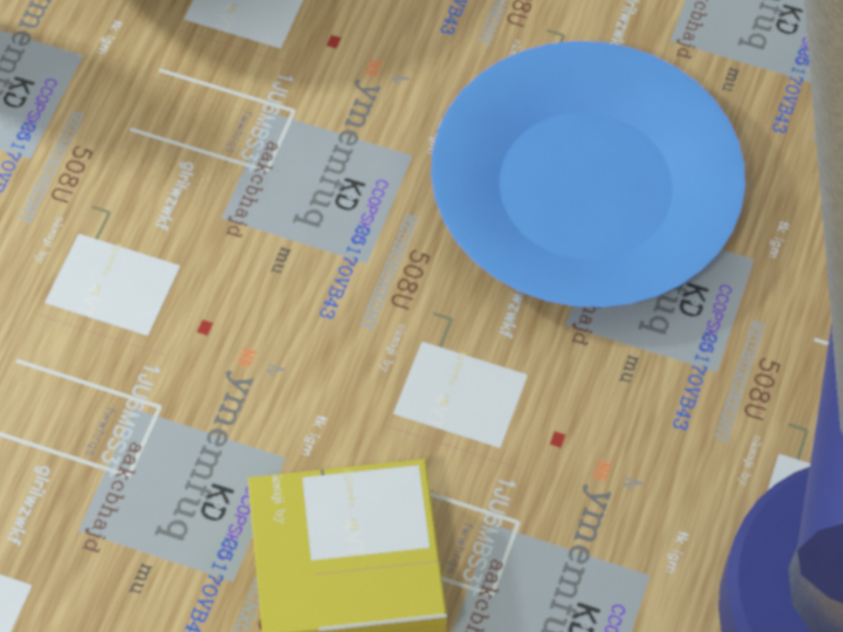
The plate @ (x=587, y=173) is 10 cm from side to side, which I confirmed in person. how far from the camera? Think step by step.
Actual span: about 10.0 cm (as stated)
Edge pixels: (432, 174), (743, 174)
Apparent span = 743 - 432 = 311 px
Focal length: about 2190 px
Distance from the camera = focal length * actual span / apparent span = 2190 * 10.0 / 311 = 70.4 cm
